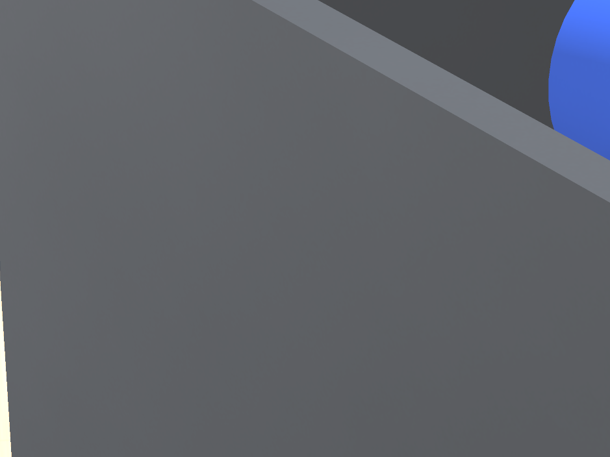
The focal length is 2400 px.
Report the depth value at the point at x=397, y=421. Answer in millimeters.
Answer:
roughly 385 mm
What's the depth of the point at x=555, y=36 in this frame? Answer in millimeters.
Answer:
roughly 549 mm
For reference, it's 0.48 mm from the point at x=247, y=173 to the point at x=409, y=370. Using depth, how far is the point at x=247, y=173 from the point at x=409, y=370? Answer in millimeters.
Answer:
That 0.48 mm doesn't fit this picture. I'd estimate 45 mm.
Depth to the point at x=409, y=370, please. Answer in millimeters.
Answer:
roughly 378 mm
